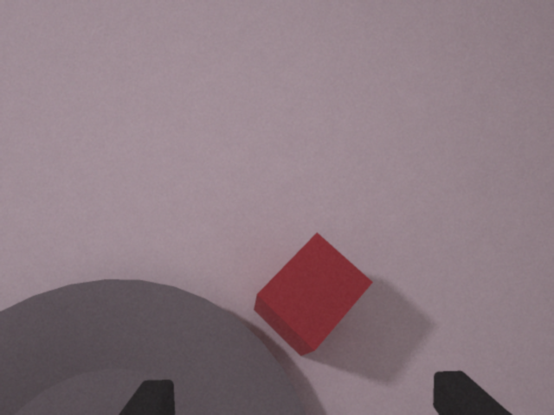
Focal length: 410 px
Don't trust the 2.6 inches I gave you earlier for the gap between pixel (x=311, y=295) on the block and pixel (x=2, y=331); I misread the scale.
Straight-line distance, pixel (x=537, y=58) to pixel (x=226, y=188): 11.7 inches.
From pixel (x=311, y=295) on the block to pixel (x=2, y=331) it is 6.7 inches.
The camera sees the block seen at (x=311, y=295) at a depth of 8.2 inches.
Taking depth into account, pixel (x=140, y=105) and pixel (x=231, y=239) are 4.9 inches apart.
